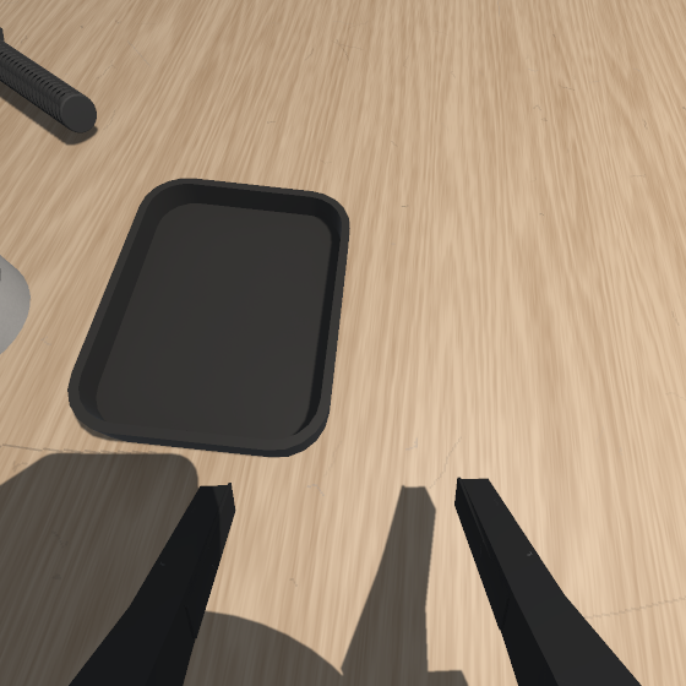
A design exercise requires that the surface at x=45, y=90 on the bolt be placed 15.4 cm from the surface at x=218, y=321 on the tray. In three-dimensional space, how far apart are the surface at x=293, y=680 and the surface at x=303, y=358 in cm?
8.9

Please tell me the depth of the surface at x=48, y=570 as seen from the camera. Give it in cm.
11.2

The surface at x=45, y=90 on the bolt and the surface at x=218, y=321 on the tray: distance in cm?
12.7

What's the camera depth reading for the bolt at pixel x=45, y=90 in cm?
16.6

